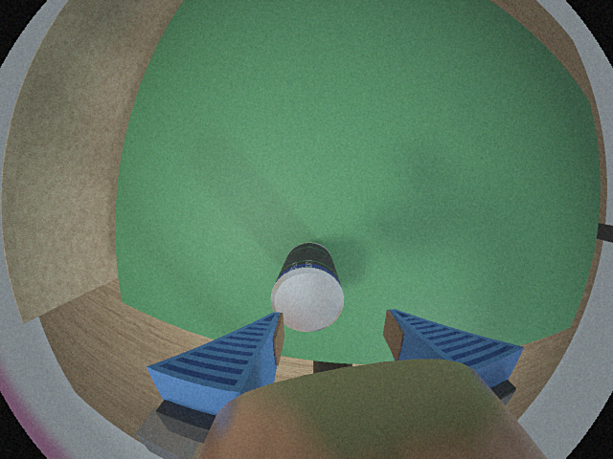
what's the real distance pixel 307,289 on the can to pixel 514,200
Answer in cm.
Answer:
42.7 cm
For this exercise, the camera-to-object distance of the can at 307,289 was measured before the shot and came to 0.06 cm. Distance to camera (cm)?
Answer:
That 0.06 cm doesn't fit this picture. I'd estimate 17.9 cm.
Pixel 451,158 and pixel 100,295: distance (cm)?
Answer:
220.9 cm
